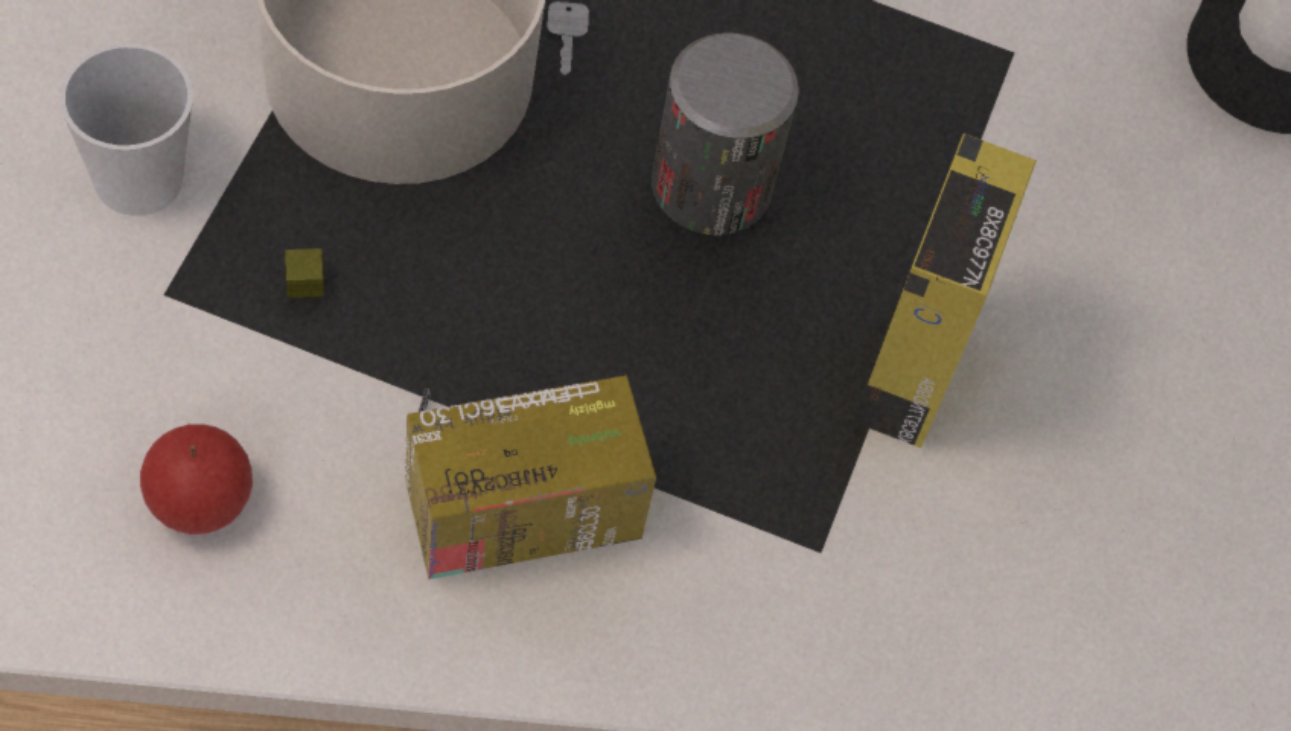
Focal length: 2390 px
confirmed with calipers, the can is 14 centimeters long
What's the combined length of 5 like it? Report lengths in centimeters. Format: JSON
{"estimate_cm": 70}
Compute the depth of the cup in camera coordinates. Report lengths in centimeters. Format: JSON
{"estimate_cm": 158}
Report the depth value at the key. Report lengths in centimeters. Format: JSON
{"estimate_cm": 169}
